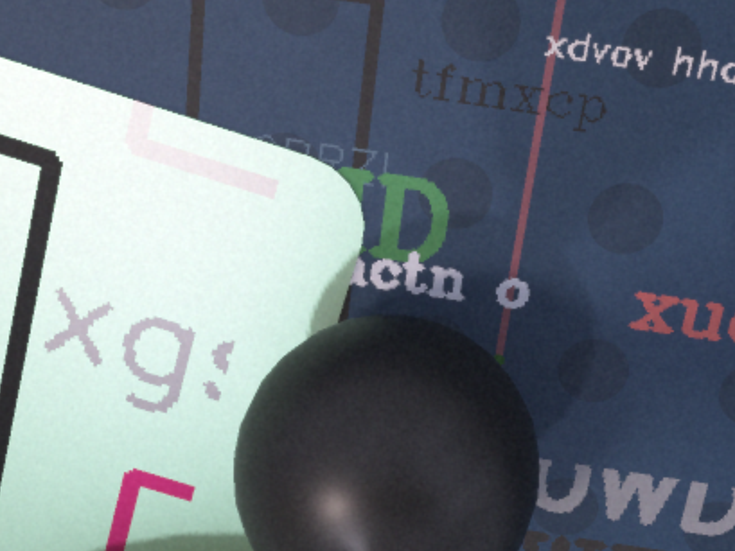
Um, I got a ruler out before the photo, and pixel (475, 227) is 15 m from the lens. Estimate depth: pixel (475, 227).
I think there's been a mix-up: it looks like 15.1 centimetres, not 15 m.
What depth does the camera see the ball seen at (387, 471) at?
12.2 centimetres
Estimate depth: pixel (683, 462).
16.2 centimetres
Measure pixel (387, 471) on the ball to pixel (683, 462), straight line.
6.4 centimetres
